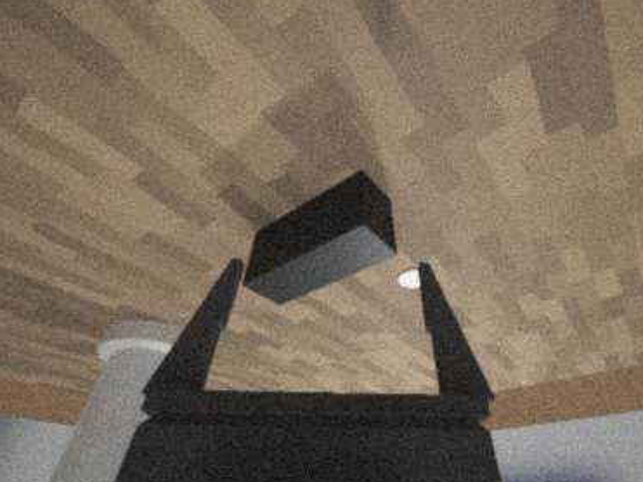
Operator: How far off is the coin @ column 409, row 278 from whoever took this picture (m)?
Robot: approximately 0.243 m
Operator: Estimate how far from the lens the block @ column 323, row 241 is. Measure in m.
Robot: approximately 0.158 m
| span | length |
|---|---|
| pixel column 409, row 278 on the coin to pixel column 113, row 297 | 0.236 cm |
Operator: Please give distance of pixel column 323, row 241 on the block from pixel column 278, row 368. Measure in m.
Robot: approximately 0.295 m
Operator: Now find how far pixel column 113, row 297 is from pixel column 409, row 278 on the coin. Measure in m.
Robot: Roughly 0.236 m. The 0.236 cm figure must have the wrong number or unit.
